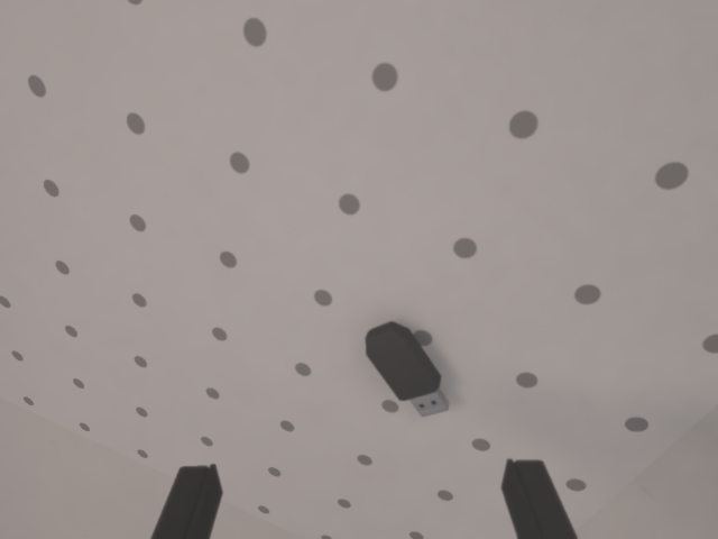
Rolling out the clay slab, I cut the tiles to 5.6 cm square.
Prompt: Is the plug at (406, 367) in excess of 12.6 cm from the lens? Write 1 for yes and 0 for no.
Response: 1

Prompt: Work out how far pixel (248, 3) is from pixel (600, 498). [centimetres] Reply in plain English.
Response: The 3D distance between pixel (248, 3) and pixel (600, 498) comes to 21.9 cm.

